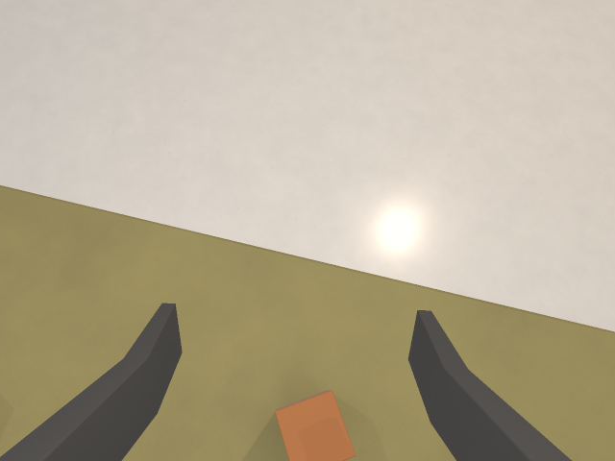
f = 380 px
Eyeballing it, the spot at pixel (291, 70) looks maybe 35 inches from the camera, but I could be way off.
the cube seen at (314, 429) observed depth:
6.9 inches
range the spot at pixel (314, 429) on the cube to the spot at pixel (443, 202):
35.5 inches
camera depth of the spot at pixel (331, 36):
47.6 inches
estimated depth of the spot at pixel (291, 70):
45.1 inches
